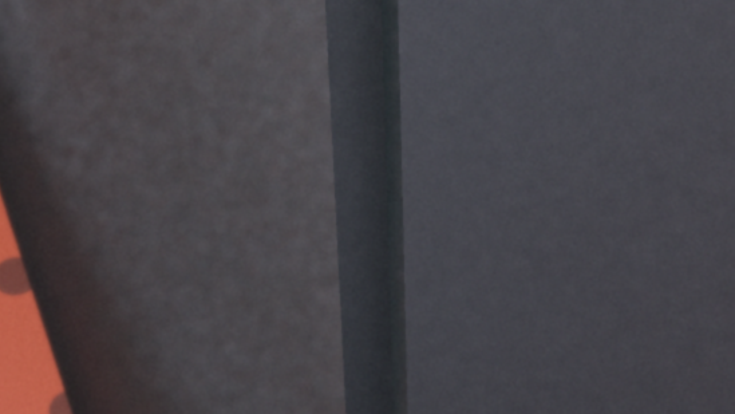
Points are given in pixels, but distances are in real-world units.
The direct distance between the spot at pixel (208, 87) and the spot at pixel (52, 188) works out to 7 inches.
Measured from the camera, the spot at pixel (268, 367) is 11 inches away.
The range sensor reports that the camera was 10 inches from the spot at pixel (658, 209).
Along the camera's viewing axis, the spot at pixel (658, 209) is 10 inches out.
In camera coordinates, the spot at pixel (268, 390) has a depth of 12 inches.
